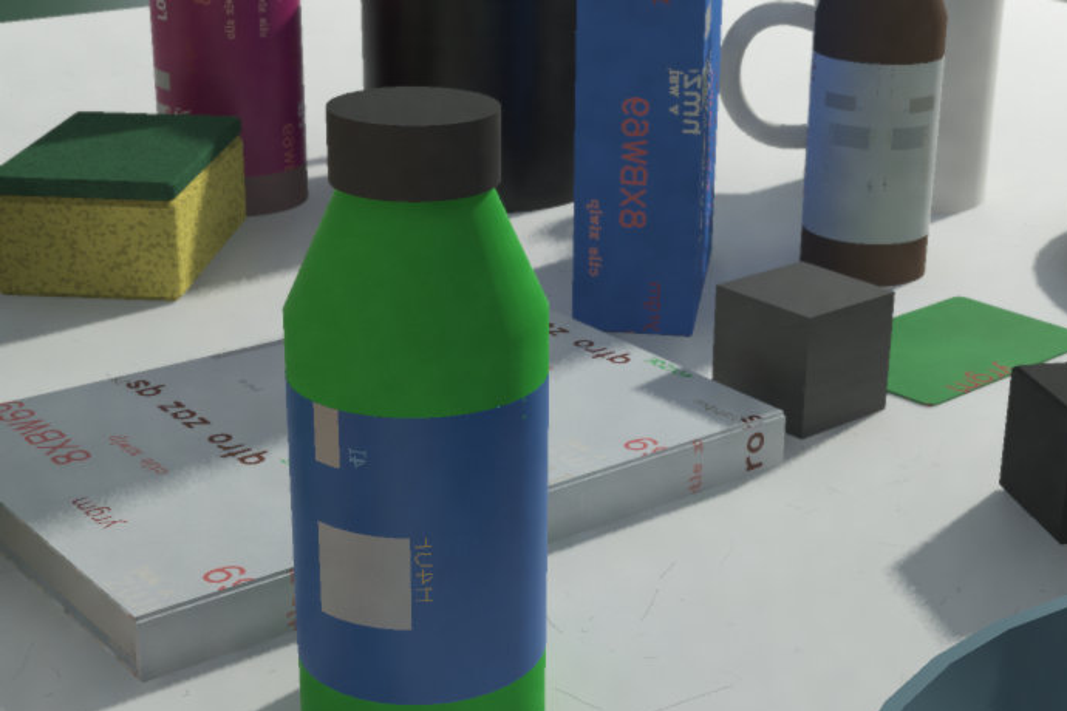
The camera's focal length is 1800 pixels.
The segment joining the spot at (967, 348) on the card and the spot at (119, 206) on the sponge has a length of 265mm.
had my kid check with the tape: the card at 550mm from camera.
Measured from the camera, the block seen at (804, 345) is 473mm away.
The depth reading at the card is 550mm.
